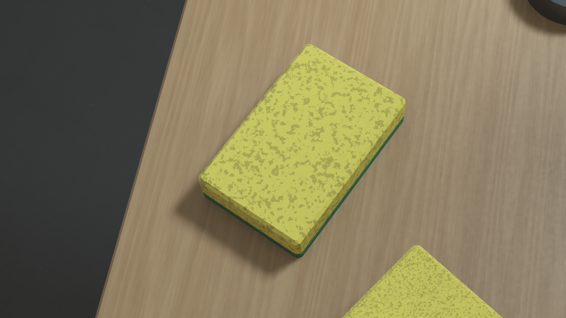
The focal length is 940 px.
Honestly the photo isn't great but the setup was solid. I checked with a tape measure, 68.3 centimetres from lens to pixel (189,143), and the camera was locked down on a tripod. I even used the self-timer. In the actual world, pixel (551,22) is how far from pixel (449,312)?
Around 25.7 centimetres.
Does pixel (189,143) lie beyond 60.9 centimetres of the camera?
Yes.
